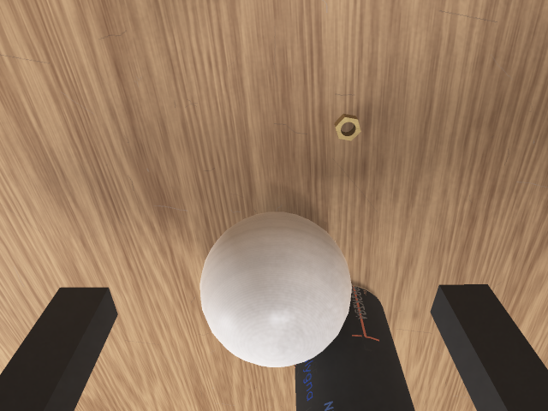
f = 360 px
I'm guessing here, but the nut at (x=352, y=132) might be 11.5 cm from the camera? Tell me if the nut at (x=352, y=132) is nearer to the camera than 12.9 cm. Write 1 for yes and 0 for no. 0
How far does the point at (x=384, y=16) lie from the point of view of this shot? 13.5 cm
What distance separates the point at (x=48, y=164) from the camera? 17 cm
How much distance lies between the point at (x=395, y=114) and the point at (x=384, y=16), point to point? 3.8 cm
